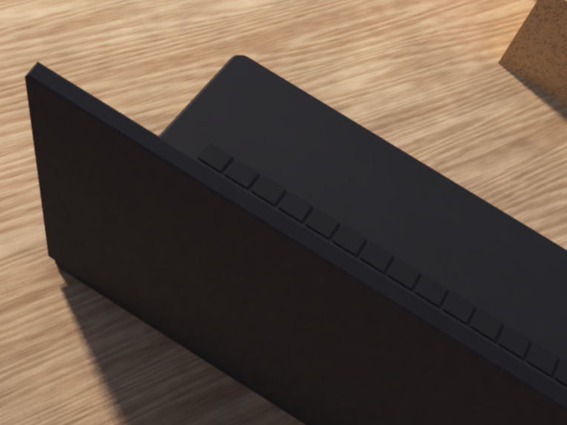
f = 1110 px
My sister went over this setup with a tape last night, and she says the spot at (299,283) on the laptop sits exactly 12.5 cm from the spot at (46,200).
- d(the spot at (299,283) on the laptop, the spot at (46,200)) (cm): 12.5
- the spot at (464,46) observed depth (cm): 69.5
